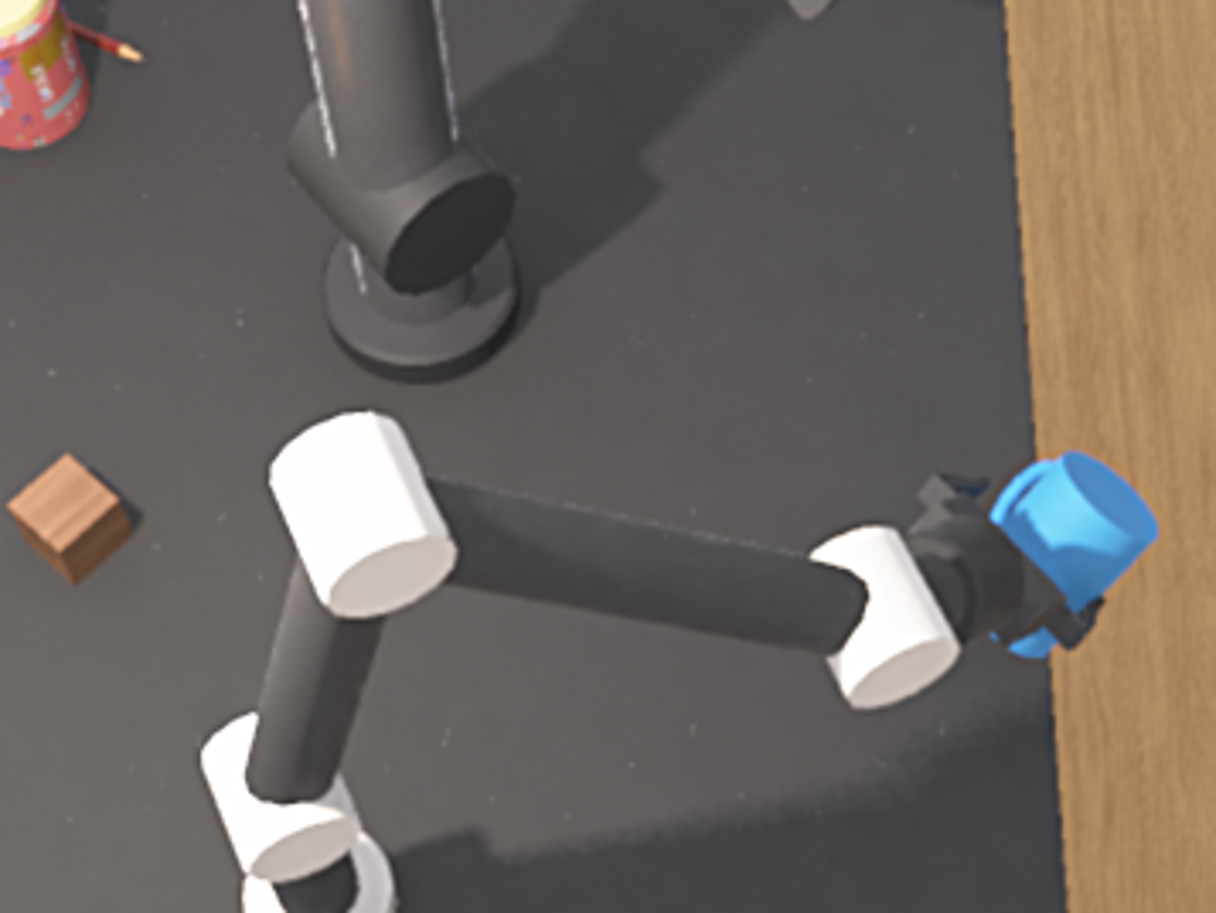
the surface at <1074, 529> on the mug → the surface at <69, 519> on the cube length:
65 centimetres
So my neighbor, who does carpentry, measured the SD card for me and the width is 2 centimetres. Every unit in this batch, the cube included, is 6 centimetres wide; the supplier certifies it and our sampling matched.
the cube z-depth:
189 centimetres
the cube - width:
6 centimetres
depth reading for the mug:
179 centimetres
